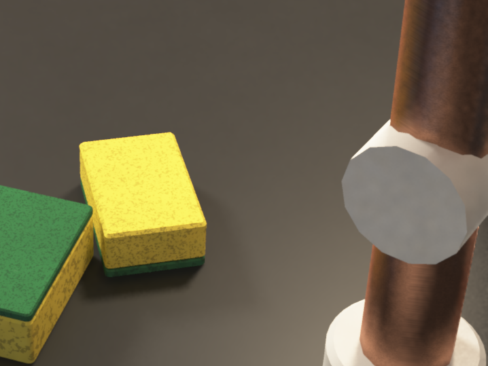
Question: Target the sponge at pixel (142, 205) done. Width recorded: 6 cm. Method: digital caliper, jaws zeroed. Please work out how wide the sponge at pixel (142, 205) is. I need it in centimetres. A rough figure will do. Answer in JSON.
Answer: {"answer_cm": 6}

